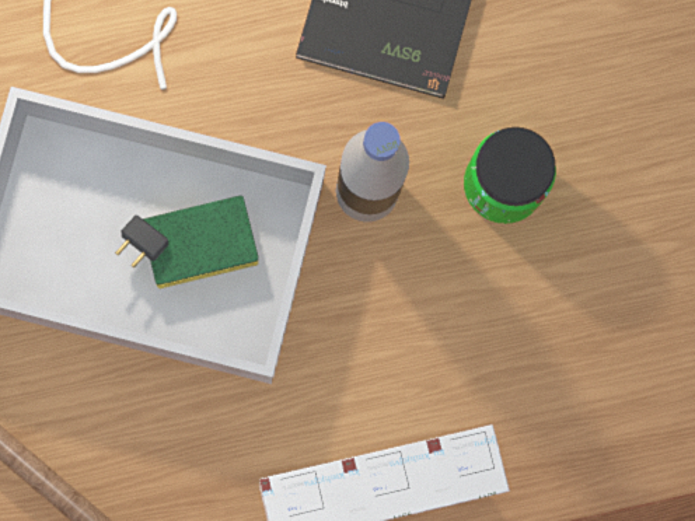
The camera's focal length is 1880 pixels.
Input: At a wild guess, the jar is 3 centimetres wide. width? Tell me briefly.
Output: Somewhere near 7 centimetres.
